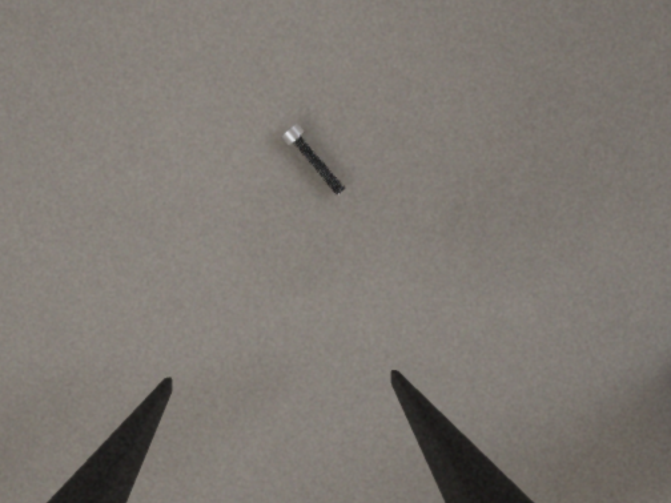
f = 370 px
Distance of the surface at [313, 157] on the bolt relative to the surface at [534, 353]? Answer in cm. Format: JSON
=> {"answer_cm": 14.7}
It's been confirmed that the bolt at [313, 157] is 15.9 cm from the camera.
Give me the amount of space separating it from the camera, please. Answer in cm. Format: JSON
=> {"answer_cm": 15.9}
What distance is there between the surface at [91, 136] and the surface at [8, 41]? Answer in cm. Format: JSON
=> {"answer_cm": 5.1}
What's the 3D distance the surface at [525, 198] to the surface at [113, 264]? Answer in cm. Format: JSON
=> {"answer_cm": 19.5}
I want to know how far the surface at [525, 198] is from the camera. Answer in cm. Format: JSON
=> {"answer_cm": 18.7}
